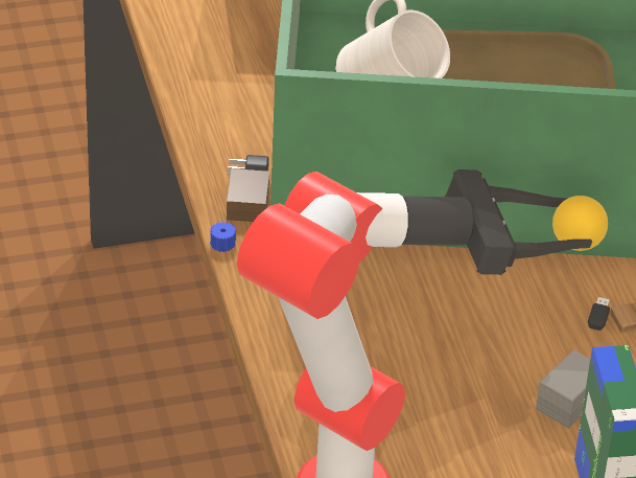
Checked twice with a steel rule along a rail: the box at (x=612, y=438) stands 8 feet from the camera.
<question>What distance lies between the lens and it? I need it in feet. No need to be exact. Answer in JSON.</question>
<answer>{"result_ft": 8}</answer>
